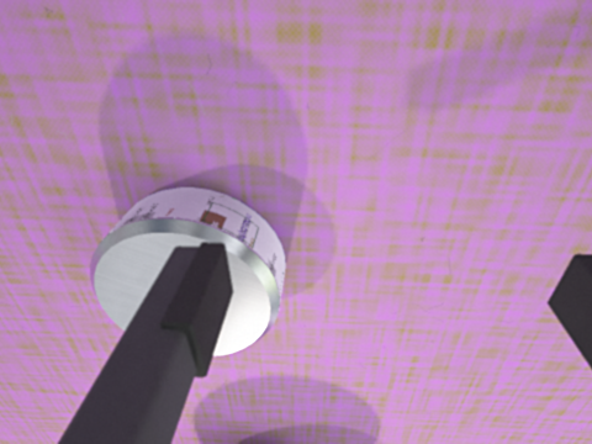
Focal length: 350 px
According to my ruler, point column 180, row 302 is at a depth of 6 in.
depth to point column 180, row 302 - 6 in
